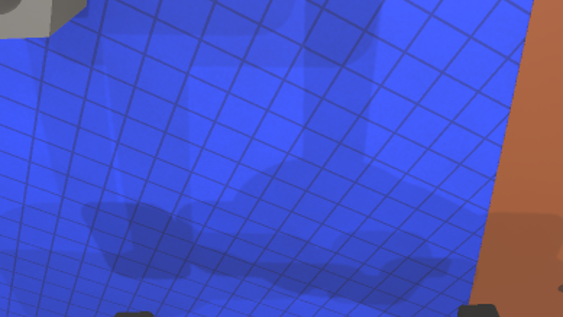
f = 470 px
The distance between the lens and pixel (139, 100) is 112 mm.
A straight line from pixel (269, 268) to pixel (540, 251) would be 80 mm long.
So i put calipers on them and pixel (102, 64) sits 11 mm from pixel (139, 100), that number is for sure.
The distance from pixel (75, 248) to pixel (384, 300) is 99 mm.
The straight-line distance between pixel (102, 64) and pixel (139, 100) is 11 mm.
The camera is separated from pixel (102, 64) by 108 mm.
